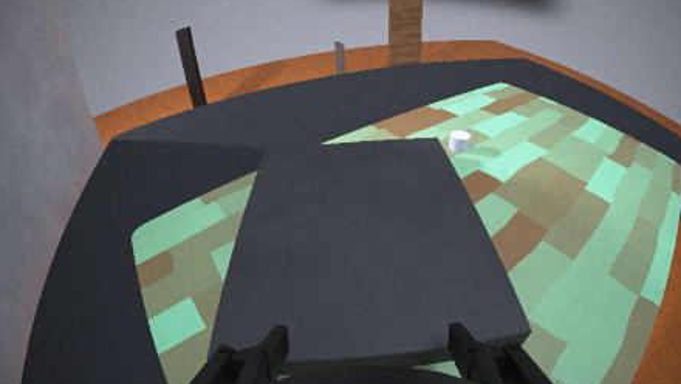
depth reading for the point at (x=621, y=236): 22 cm.
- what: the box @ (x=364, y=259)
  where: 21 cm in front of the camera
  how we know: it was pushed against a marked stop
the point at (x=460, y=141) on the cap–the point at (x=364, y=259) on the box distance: 20 cm.
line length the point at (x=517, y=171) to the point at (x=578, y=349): 21 cm.
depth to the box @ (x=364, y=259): 21 cm.
